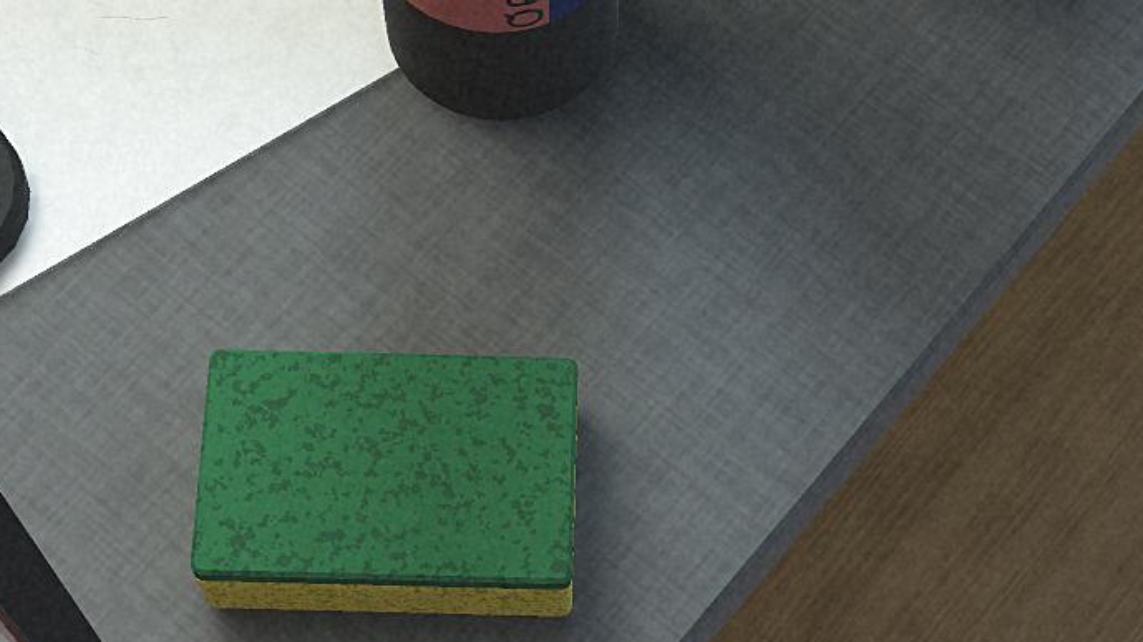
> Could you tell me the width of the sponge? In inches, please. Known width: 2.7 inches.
2.7
